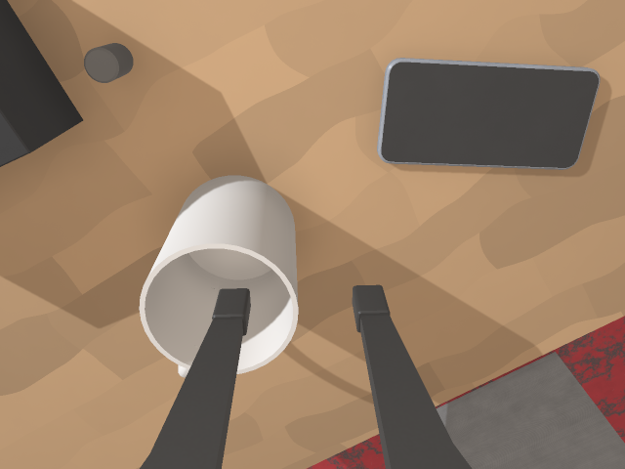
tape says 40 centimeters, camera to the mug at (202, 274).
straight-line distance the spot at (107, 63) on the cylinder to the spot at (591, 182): 36 centimeters.
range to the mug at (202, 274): 40 centimeters.
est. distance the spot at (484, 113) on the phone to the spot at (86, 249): 32 centimeters.
